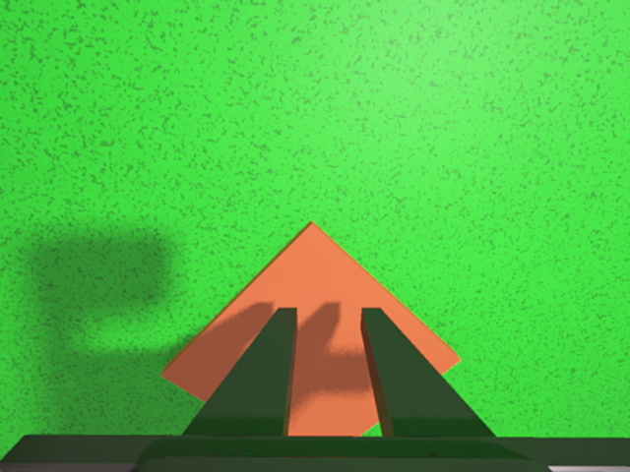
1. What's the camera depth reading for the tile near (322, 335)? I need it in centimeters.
Approx. 13.7 centimetres.
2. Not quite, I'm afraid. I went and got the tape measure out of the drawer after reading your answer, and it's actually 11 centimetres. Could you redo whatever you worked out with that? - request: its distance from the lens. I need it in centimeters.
11 centimetres.
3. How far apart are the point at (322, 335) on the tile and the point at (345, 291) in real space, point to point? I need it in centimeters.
Approx. 2 centimetres.
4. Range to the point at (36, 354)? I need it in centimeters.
Approx. 11.2 centimetres.
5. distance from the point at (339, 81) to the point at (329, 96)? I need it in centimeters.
Approx. 0.5 centimetres.
